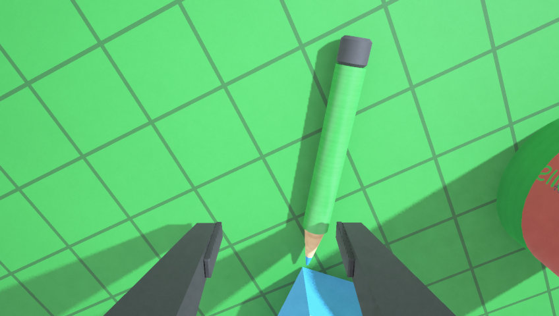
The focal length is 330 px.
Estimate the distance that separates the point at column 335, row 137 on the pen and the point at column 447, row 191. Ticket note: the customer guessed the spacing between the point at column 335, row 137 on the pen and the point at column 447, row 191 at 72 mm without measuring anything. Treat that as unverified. 58 mm
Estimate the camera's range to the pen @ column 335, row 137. 116 mm
